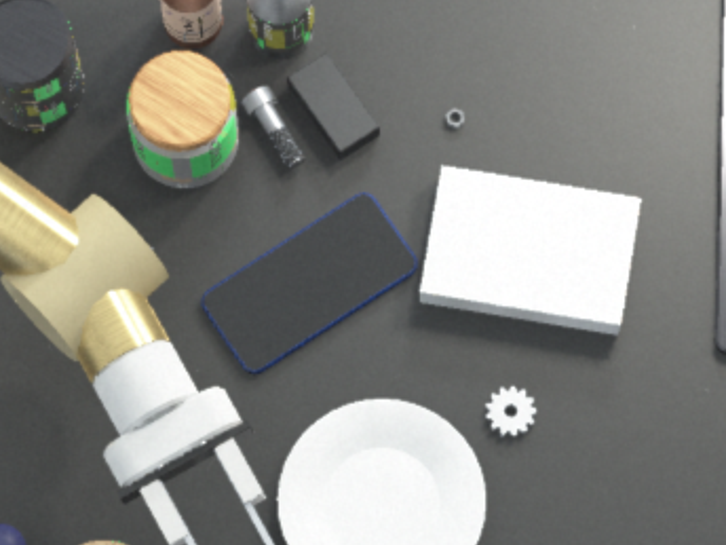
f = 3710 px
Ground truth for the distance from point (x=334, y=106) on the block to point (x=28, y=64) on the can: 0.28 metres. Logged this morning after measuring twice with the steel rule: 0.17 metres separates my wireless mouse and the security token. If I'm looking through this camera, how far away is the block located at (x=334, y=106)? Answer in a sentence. It's 3.27 metres away.
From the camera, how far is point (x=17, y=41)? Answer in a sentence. The depth is 3.18 metres.
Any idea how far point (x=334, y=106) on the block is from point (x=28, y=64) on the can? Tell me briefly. 0.28 metres
